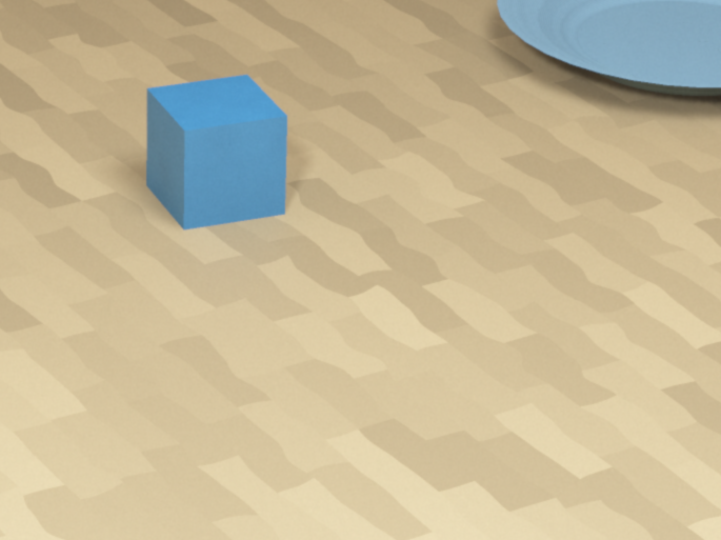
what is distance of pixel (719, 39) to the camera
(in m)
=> 1.64 m
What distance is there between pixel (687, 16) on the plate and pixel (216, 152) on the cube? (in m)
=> 0.33 m
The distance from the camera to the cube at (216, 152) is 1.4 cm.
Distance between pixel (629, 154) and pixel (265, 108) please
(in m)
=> 0.18 m
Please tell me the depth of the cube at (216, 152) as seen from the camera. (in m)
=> About 1.43 m, going by the photo. Is 1.4 cm a typo?
